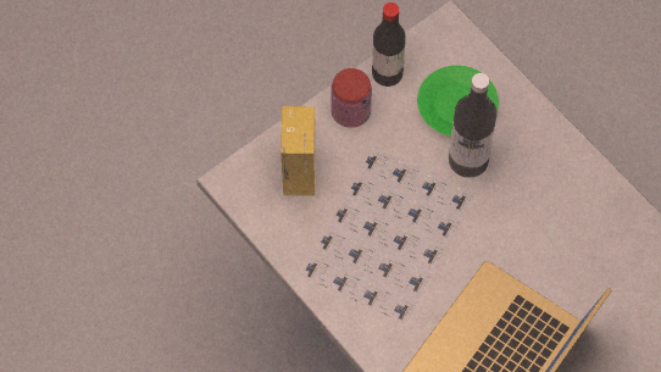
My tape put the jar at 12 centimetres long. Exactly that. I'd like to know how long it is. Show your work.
Physical size = 12.0 cm (from the question)
So the length is 12.0 cm.
